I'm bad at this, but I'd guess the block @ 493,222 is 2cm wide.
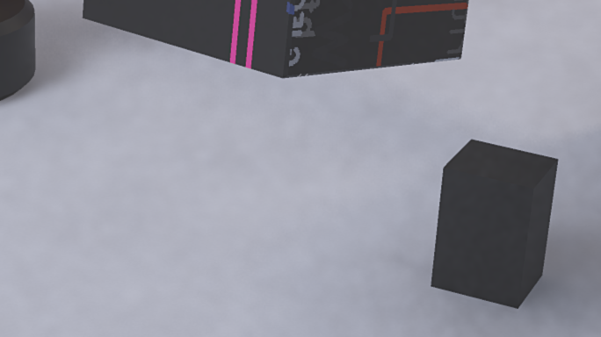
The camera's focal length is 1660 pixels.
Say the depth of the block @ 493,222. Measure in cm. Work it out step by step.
Actual span ≈ 4.1 cm
Endpoints: (439, 216), (548, 231)
Apparent span = sqrt((548 - 439)^2 + (231 - 216)^2) = 110 px
Depth = focal length * actual span / apparent span = 1660 * 4.1 / 110 = 61.9 cm
